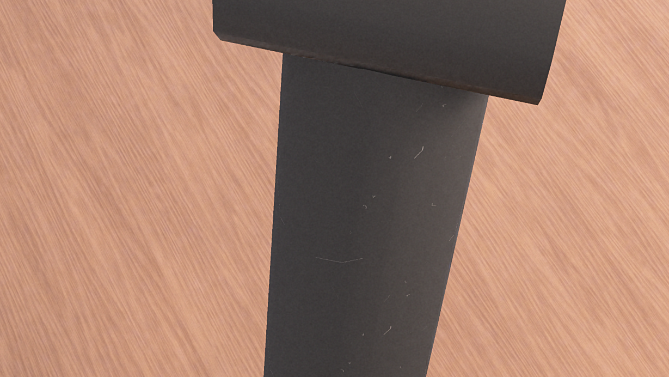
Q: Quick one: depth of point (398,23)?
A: 24.2 inches
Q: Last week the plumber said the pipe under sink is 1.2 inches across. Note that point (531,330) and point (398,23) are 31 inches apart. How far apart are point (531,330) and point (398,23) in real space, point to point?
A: 31 inches
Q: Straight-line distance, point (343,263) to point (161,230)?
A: 25.5 inches
